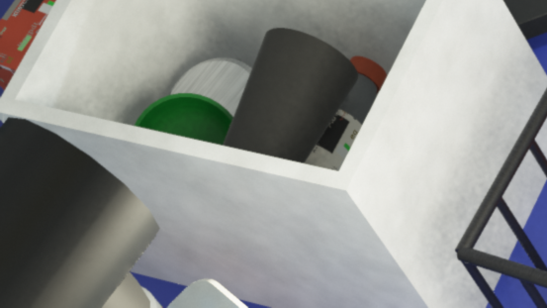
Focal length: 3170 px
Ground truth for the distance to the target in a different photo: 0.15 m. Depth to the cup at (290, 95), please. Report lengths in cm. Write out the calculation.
Physical size ≈ 6.6 cm
Opposite edges: (246, 82), (333, 116)
Apparent size = √((333 - 246)² + (116 - 82)²) = 93 px
Distance from the camera = focal length · physical size / apparent size = 3170 · 6.6 / 93 = 225.0 cm
